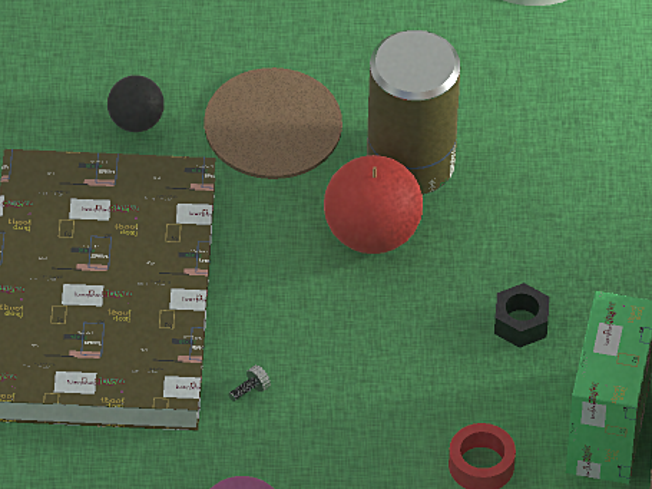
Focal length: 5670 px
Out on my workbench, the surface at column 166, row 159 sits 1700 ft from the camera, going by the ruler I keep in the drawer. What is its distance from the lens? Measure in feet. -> 1700 ft can't be right. It looks like about 13.8 ft.
